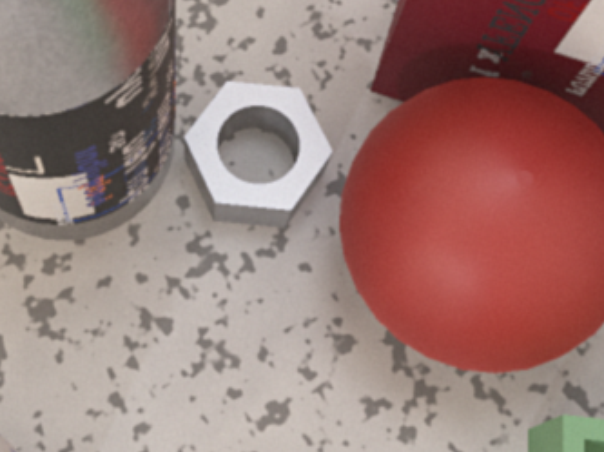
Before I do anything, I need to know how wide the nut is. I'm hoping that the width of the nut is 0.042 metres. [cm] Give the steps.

Distance from the camera: about 29.7 cm
Edges: (186, 147), (327, 161)
Apparent size = sqrt((327 - 186)^2 + (161 - 147)^2) = 142 px
Focal length: about 1200 px
Real size = distance from the camera * apparent size / focal length = 29.7 * 142 / 1200 = 3.5 cm
